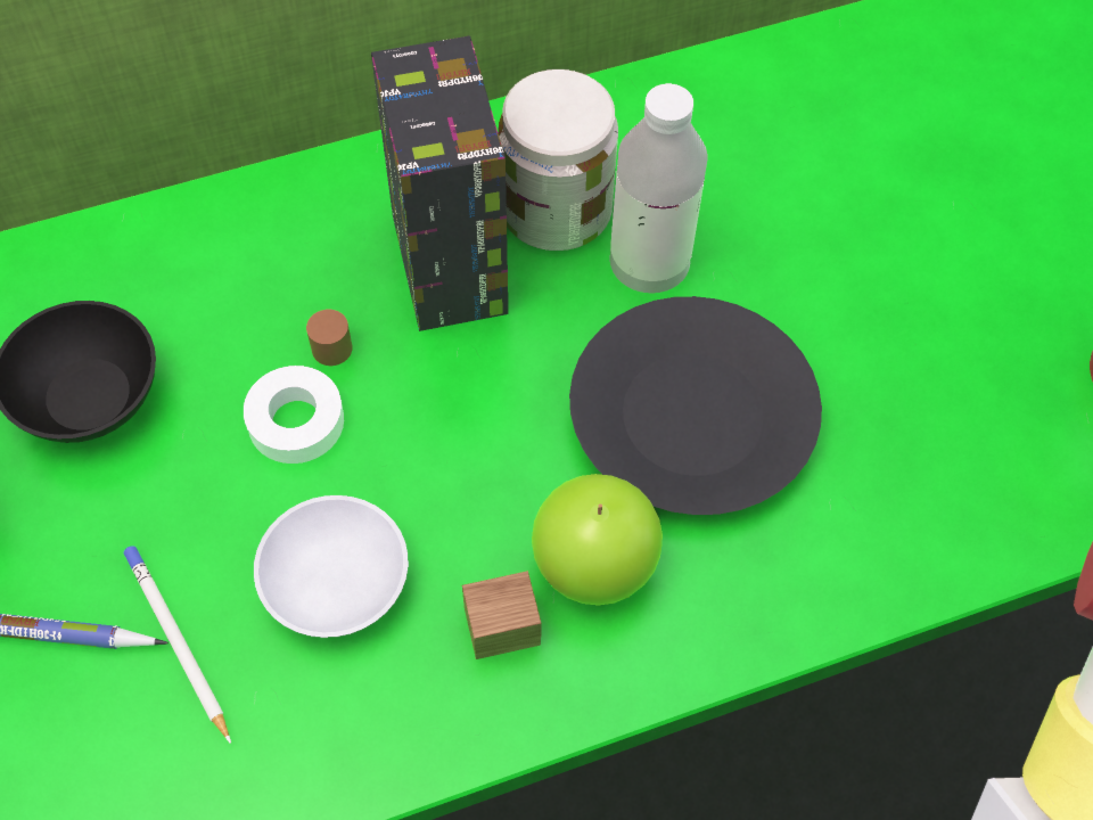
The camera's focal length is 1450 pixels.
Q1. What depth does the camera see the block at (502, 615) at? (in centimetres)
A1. around 87.6 centimetres

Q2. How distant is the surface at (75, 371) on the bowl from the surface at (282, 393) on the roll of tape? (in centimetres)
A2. around 14.7 centimetres

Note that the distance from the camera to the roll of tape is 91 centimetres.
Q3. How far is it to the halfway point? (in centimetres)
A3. 45.5 centimetres

